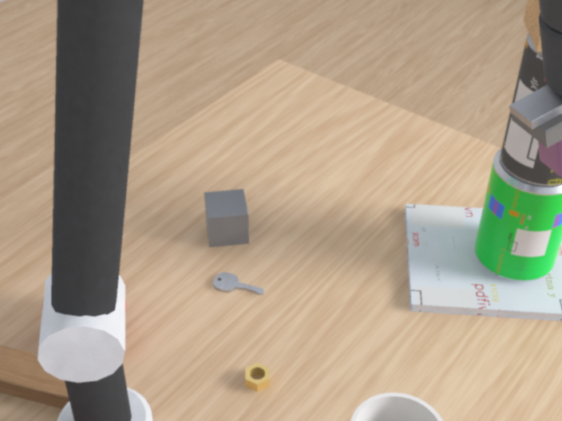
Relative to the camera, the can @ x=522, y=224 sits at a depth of 73 cm.
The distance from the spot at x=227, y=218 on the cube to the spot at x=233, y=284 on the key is 6 cm.
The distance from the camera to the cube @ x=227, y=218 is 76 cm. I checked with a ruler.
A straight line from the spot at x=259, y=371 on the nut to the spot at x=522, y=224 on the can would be 25 cm long.
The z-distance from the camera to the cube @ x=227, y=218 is 76 cm.
